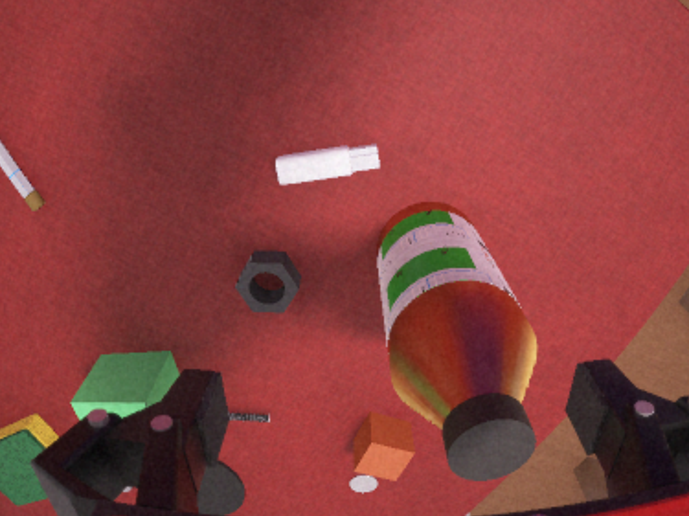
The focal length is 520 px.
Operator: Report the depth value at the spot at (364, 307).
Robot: 0.32 m
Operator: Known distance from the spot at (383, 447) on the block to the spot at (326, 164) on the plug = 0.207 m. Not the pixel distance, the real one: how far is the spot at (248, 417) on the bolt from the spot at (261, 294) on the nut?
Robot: 0.111 m
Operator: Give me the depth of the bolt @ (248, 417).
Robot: 0.383 m
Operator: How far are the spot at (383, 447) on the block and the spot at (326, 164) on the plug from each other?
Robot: 0.207 m
